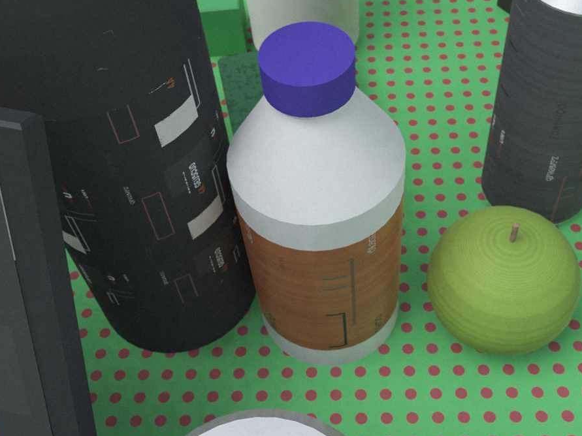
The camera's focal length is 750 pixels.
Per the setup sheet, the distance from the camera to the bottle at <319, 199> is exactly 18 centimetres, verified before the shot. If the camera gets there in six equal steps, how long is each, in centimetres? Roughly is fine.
3 centimetres
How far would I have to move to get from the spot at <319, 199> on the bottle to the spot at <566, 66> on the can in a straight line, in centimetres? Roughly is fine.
about 8 centimetres
